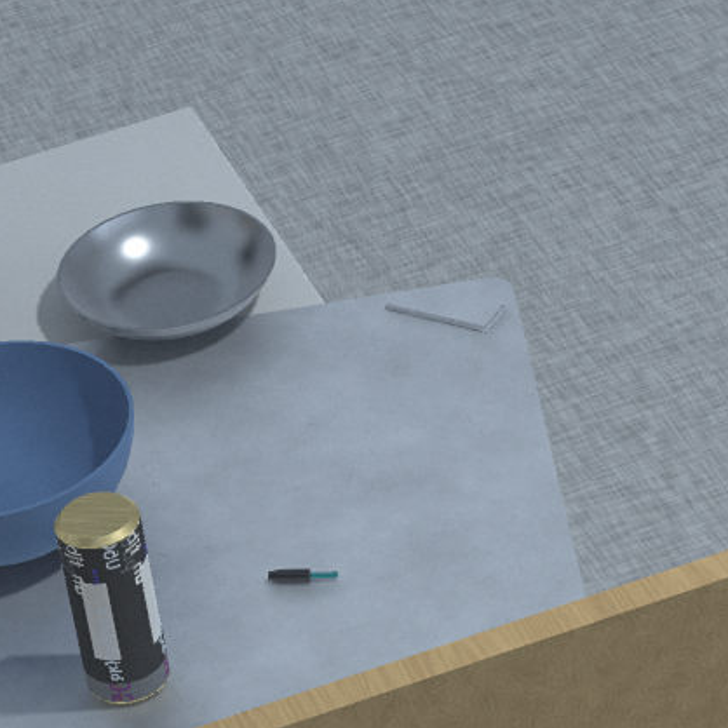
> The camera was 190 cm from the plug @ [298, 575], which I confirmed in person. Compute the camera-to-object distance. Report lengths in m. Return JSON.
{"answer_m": 1.9}
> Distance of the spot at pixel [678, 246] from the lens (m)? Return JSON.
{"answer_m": 3.12}
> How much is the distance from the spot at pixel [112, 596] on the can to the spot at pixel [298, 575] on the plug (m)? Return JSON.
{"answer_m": 0.12}
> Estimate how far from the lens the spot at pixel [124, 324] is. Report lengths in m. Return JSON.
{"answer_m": 2.09}
